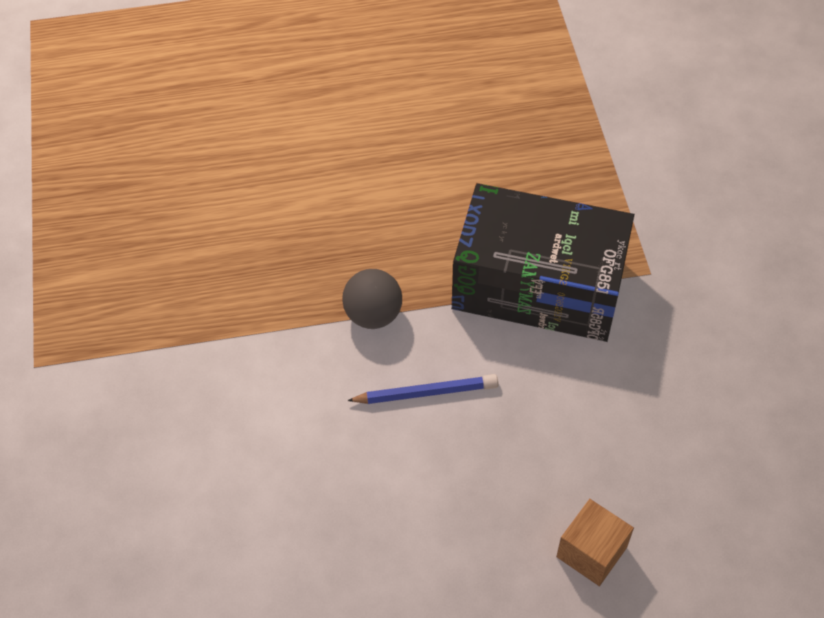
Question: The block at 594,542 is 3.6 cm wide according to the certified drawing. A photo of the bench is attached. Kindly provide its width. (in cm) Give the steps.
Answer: Actual size = 3.6 cm (your figure)
There's nothing to calculate: the width is 3.6 cm.
